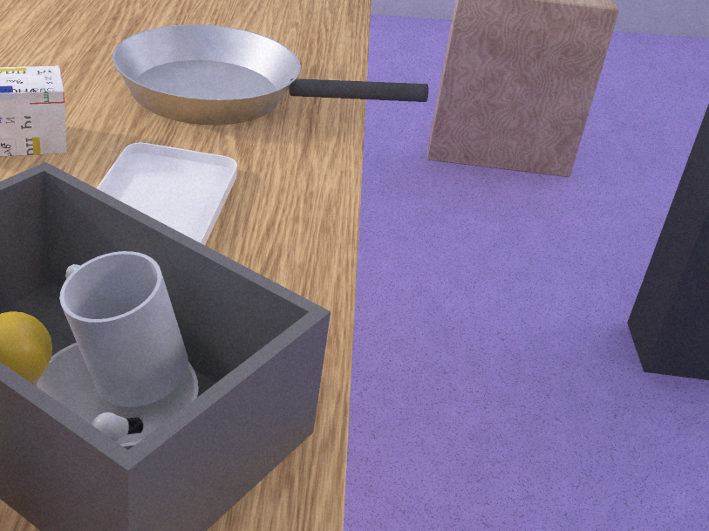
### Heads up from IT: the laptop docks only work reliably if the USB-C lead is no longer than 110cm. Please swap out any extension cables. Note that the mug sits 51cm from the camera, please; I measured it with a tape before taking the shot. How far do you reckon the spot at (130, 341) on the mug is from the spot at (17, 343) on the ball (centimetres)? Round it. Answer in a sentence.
The straight-line distance between the spot at (130, 341) on the mug and the spot at (17, 343) on the ball is 6cm.

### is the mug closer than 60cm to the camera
yes

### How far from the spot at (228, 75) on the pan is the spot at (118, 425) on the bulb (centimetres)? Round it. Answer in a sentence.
The straight-line distance between the spot at (118, 425) on the bulb and the spot at (228, 75) on the pan is 55cm.

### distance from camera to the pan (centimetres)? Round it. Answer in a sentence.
The camera sees the pan at a depth of 98cm.

